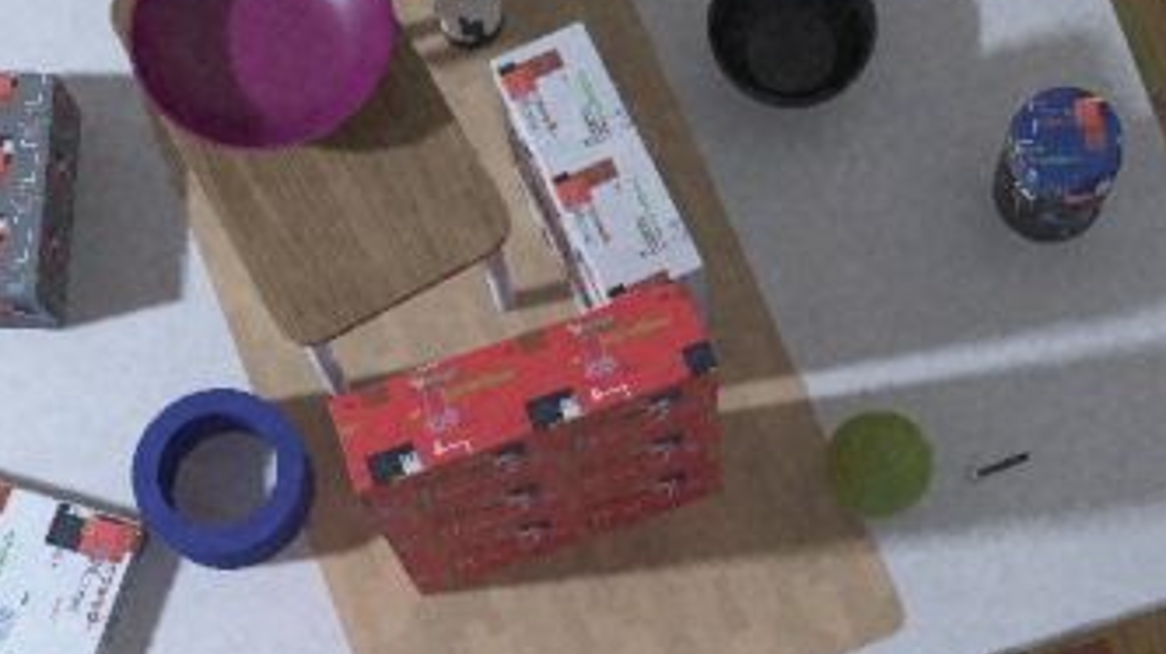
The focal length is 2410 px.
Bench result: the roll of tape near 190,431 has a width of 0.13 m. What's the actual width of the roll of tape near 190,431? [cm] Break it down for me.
Physical size ≈ 13.0 cm, as given
Answer: 13.0 cm
